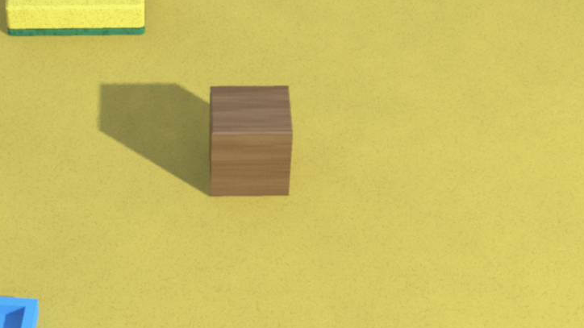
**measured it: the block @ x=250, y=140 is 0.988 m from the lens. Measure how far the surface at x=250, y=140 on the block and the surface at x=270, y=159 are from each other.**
About 0.023 m.

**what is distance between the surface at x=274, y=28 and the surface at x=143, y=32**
About 0.1 m.

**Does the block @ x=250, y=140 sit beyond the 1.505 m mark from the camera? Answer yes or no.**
No.

